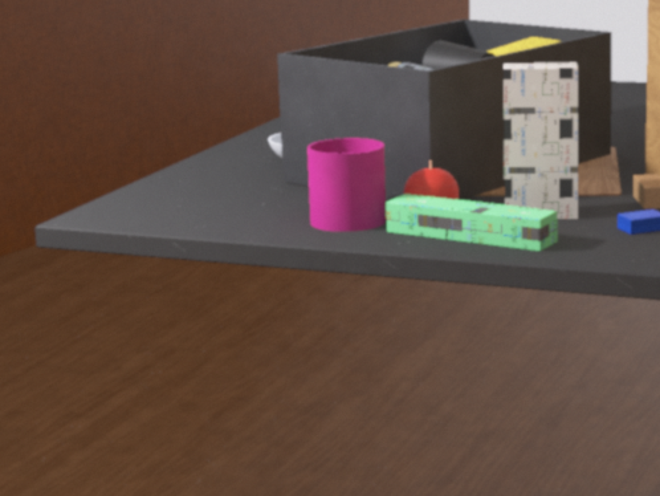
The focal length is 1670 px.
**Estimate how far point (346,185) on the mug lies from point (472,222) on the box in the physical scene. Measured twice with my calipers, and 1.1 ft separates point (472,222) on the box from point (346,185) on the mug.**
1.1 ft

